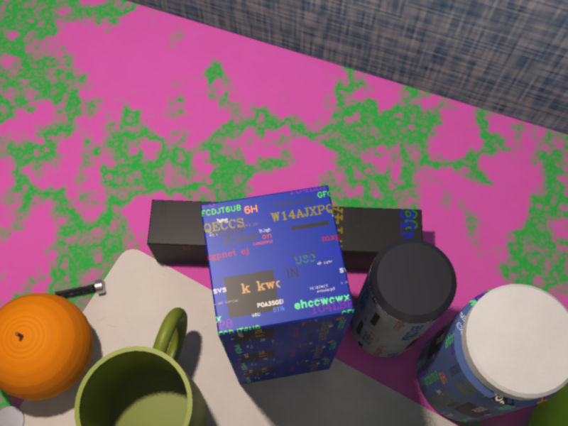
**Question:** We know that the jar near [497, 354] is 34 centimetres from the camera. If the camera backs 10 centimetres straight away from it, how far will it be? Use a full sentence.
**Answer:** Going by the figure you gave, it's 44 centimetres.

